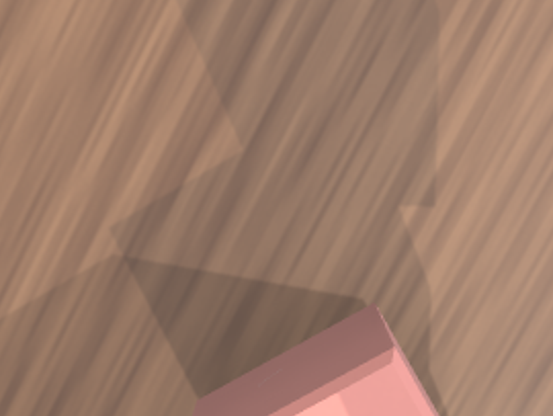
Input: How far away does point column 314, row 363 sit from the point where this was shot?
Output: 125 mm
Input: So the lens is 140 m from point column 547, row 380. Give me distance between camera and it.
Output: 140 m can't be right. It looks like about 141 mm.
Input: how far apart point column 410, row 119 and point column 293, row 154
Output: 16 mm
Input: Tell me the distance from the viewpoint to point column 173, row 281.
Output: 140 mm
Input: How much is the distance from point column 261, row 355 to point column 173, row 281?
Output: 16 mm
